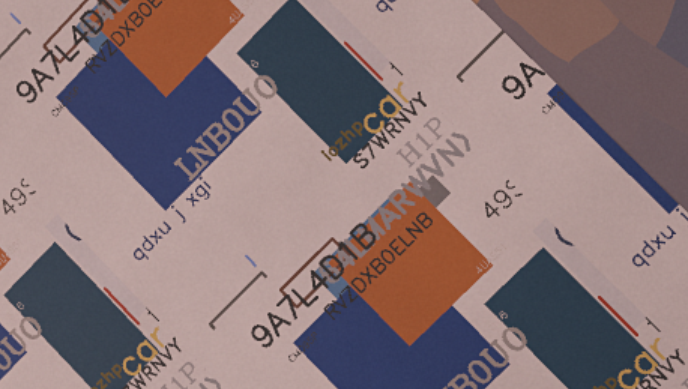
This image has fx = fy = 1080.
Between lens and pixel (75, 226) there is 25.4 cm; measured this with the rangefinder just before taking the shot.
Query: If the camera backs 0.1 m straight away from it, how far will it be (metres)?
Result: 0.354 m
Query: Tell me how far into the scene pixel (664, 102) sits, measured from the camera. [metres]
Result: about 0.239 m
